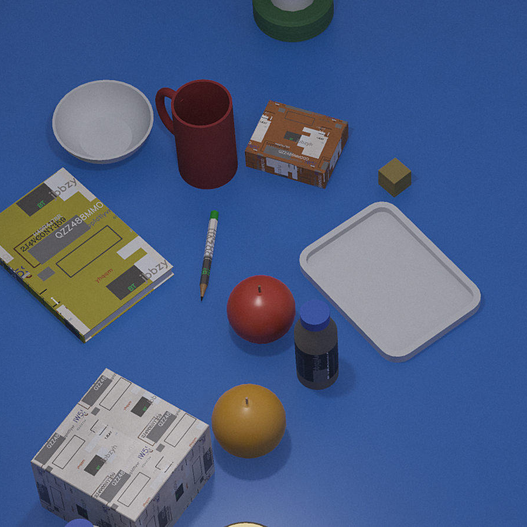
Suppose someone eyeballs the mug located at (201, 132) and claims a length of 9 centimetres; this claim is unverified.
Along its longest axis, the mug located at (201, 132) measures 12 centimetres.
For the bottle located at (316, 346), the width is 4 centimetres.
